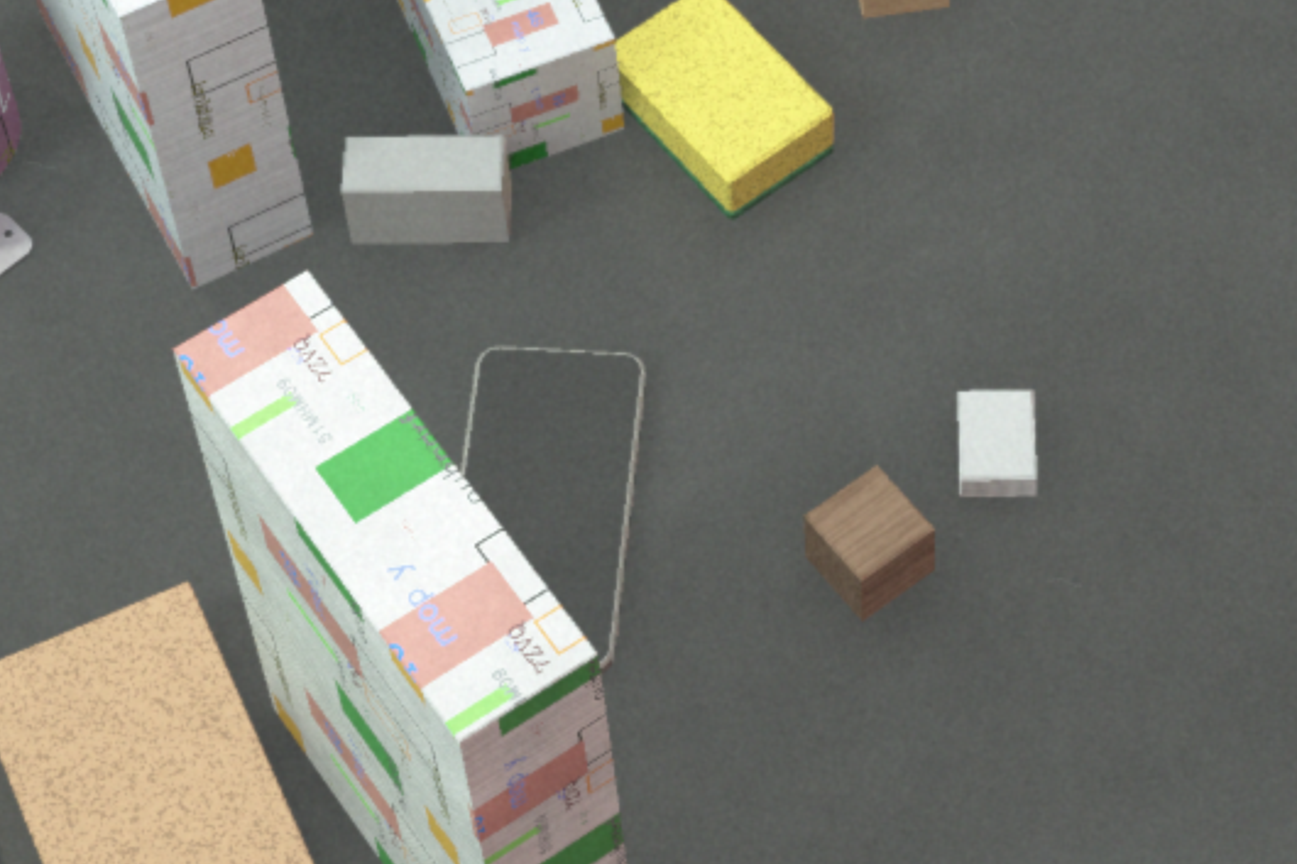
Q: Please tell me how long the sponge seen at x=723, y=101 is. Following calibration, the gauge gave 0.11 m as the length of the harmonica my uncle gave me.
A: ~0.1 m
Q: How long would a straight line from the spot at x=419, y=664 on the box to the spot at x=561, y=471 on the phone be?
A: ~0.37 m
